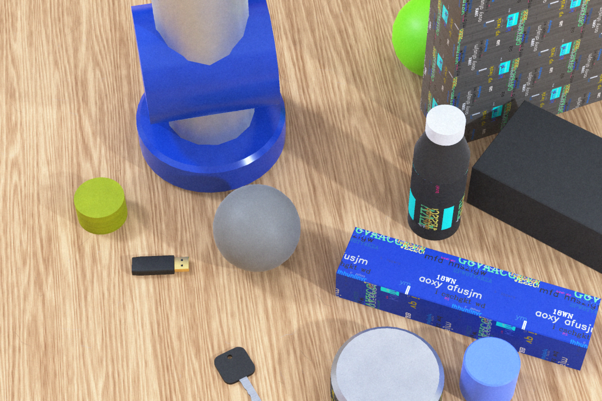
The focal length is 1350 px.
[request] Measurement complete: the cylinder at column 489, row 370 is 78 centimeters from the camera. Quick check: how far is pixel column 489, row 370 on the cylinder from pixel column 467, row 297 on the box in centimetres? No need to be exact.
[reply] roughly 5 centimeters
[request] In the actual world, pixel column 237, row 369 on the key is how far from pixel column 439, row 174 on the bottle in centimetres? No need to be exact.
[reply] roughly 17 centimeters
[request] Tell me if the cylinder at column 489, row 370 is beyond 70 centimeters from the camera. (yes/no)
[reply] yes
